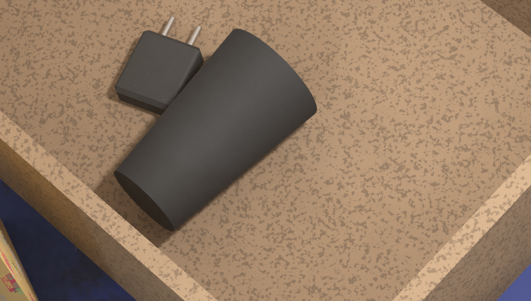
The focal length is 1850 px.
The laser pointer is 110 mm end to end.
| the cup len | 125 mm |
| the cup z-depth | 1085 mm |
